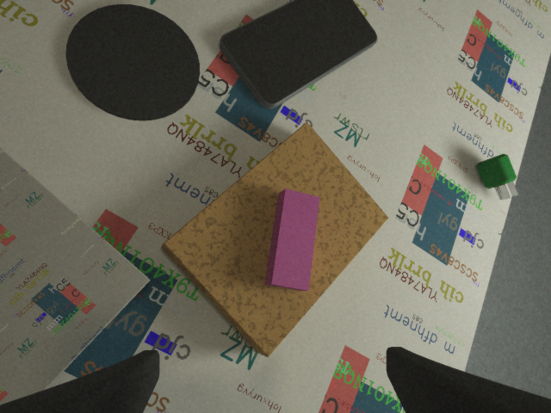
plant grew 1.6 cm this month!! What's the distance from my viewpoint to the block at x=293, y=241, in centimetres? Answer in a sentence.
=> The block at x=293, y=241 sits 27.2 cm from the camera.
